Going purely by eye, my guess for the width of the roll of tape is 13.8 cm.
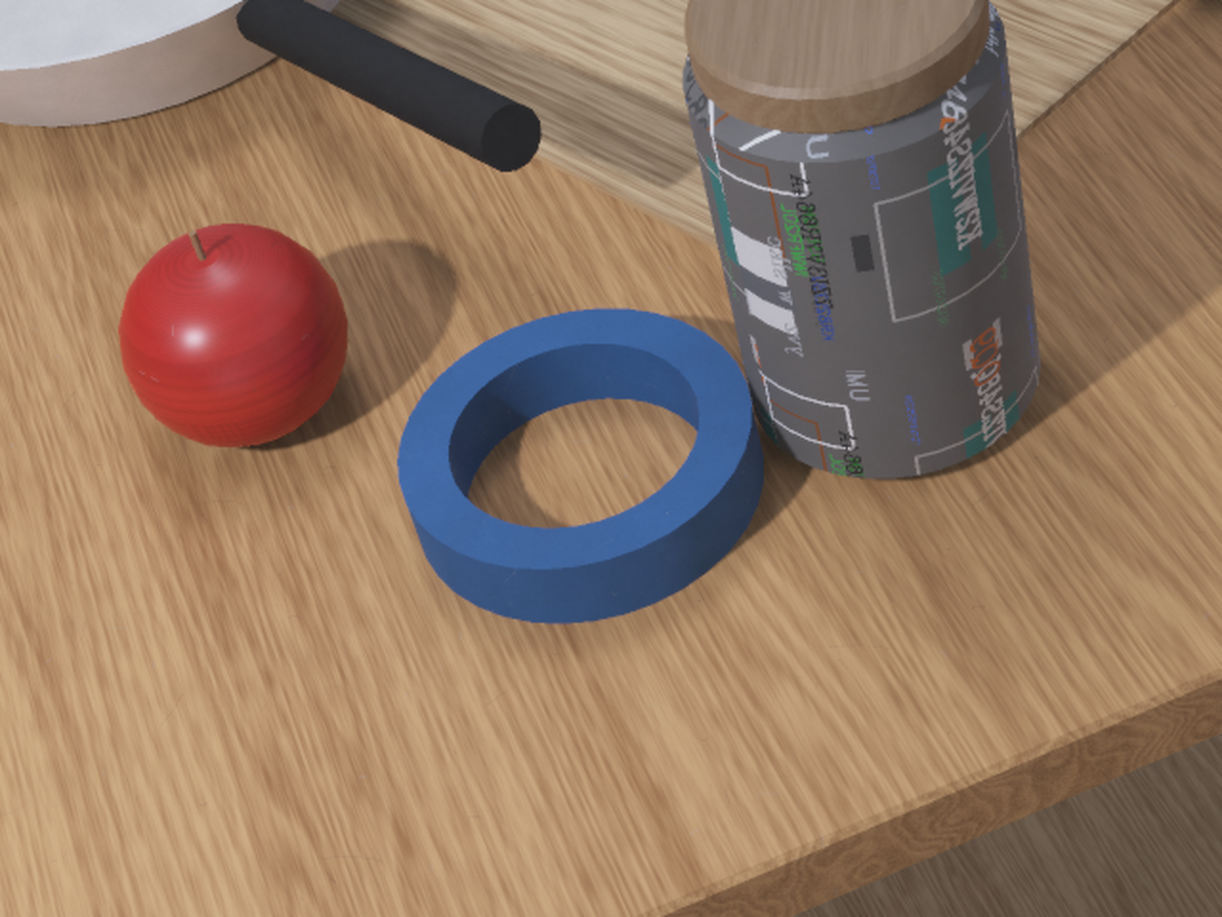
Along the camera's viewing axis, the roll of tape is 73.4 cm out.
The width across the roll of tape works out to 10.4 cm.
